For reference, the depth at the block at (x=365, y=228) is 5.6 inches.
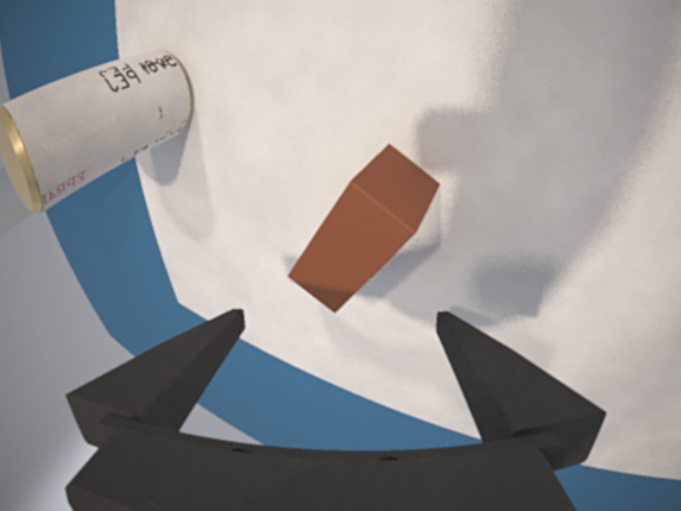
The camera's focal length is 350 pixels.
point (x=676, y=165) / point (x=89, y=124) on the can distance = 11.4 inches
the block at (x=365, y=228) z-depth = 5.6 inches
